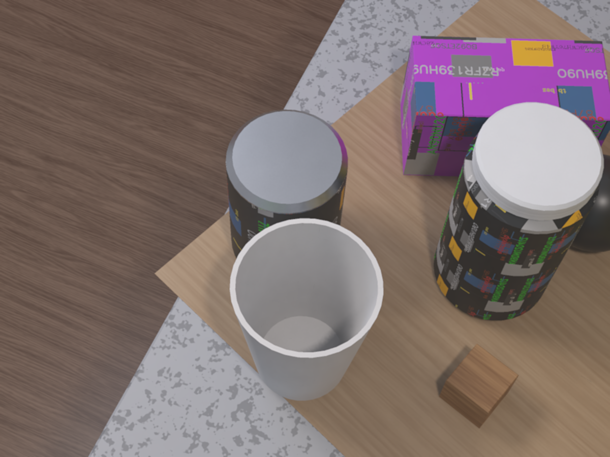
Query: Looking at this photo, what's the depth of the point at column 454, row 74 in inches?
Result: 27.1
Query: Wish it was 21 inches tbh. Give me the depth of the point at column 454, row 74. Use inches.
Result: 27.1
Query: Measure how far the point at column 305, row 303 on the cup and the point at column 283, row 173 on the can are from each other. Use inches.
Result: 4
